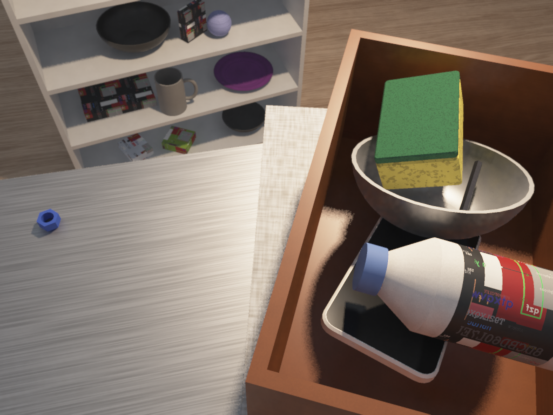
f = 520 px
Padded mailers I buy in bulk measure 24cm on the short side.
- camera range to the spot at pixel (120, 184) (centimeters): 48.3
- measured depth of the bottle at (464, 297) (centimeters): 29.1
